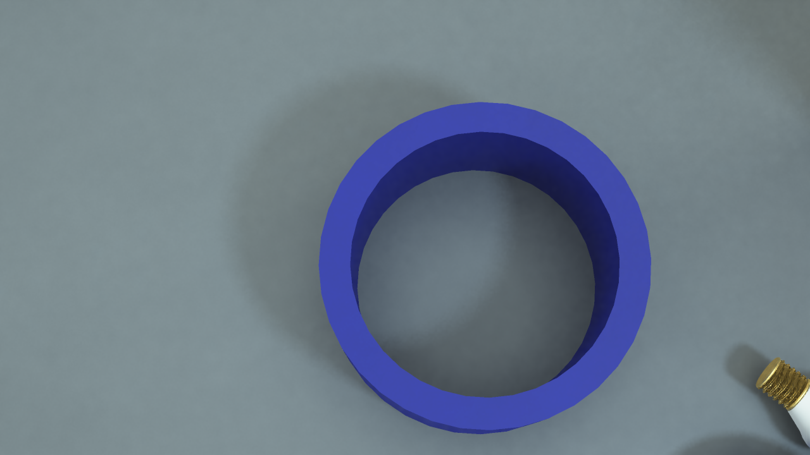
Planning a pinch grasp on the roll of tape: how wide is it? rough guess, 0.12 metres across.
0.093 metres
